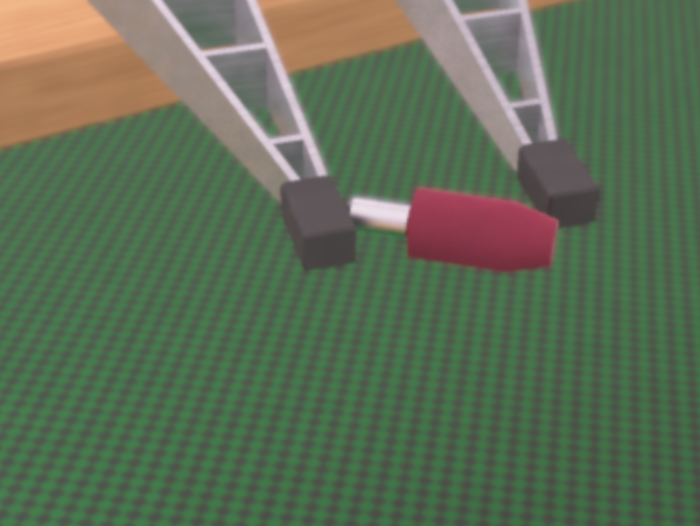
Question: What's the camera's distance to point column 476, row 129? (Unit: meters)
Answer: 2.617

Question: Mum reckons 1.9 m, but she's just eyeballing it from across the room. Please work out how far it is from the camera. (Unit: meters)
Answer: 2.617

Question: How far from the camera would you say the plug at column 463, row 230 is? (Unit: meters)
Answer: 0.277

